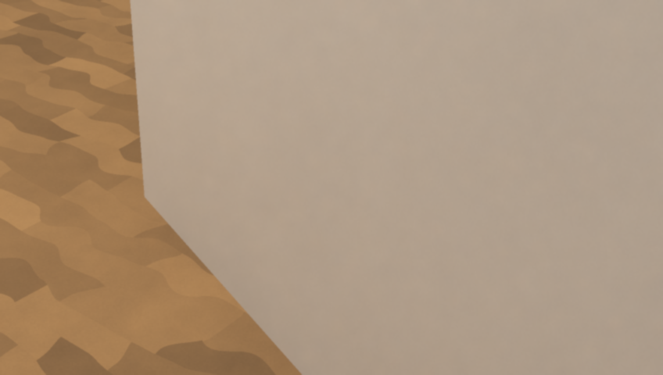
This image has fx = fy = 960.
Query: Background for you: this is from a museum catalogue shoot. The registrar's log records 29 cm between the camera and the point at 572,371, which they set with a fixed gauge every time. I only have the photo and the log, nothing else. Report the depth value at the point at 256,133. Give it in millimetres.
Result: 439mm
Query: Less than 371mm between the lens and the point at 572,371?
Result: Yes
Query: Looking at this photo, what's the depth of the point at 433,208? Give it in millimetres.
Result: 332mm
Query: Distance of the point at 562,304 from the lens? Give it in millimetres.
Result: 286mm
